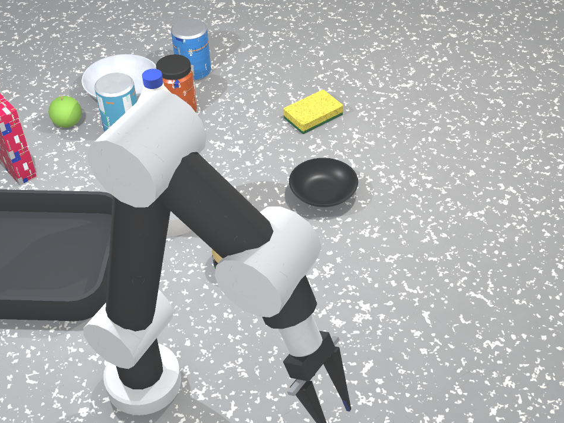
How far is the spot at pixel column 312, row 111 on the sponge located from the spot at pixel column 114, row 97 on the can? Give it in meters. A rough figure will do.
Roughly 0.4 meters
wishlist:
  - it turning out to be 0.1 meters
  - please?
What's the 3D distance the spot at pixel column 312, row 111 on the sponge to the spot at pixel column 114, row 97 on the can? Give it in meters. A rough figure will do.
Roughly 0.4 meters
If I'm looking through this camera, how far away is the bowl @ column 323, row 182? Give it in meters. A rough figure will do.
Roughly 1.6 meters
